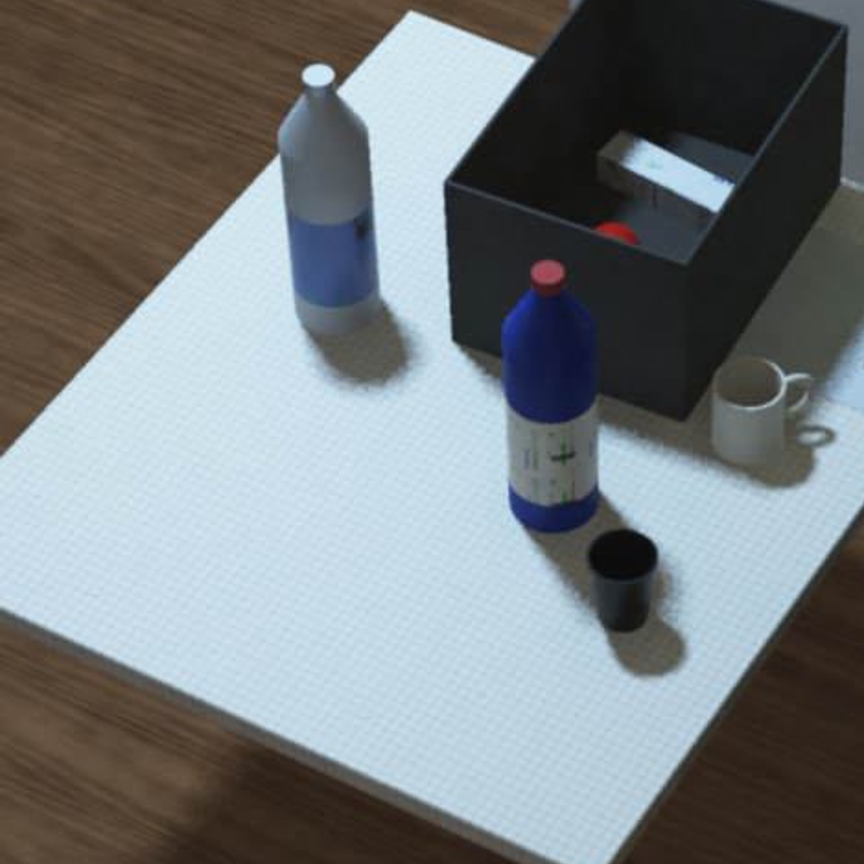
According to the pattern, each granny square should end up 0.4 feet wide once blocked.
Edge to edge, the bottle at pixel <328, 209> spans 0.3 feet.
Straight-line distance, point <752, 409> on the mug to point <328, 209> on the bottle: 1.5 feet.
